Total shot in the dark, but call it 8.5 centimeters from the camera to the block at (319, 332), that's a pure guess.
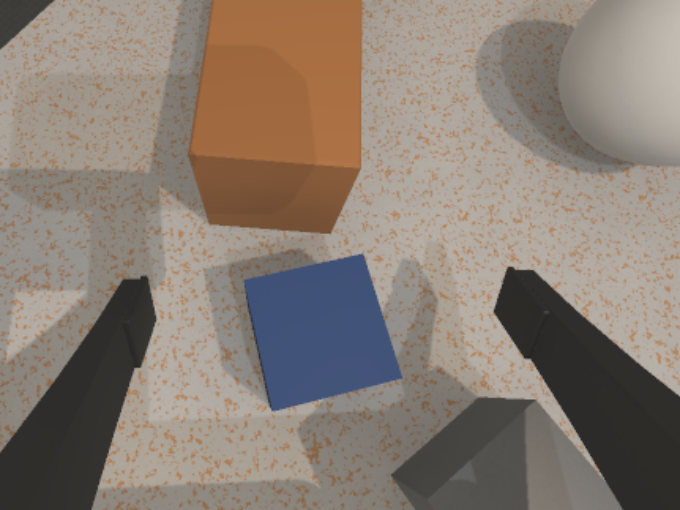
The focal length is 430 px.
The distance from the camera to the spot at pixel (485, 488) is 10.9 centimeters.
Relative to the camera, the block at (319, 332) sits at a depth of 10.9 centimeters.
